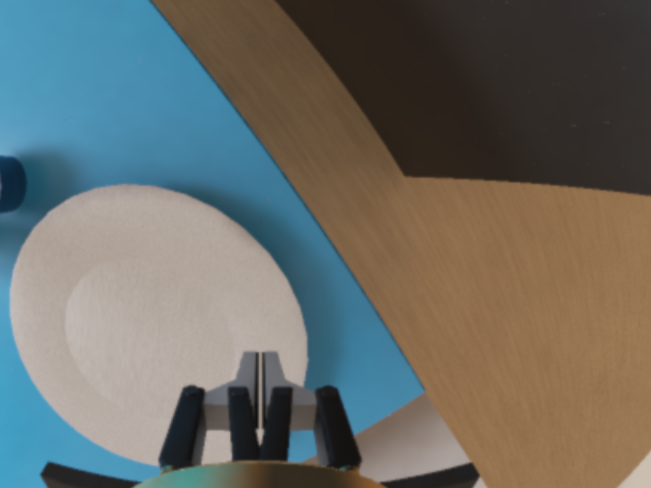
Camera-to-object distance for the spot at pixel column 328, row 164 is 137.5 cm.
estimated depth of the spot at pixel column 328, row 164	137.5 cm
